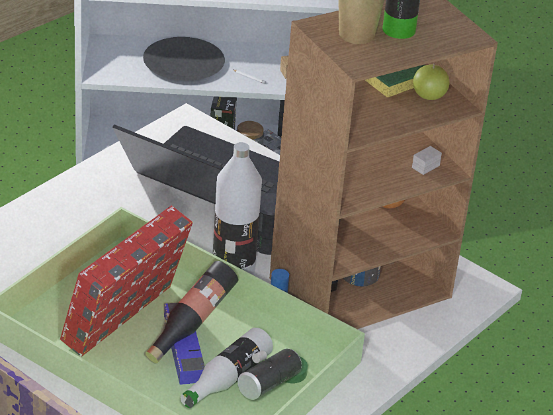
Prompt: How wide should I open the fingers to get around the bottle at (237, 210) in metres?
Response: 0.09

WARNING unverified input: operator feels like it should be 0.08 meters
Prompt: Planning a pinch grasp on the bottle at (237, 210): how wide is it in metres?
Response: 0.09

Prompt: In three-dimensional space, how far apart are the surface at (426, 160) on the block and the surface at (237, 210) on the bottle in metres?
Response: 0.38

